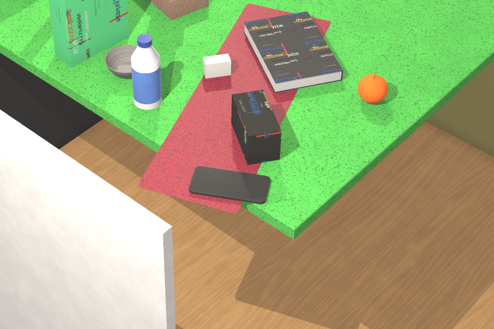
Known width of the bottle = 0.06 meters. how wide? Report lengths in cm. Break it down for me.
True size = 6.0 cm (from the question)
There's nothing to calculate: the width is 6.0 cm.
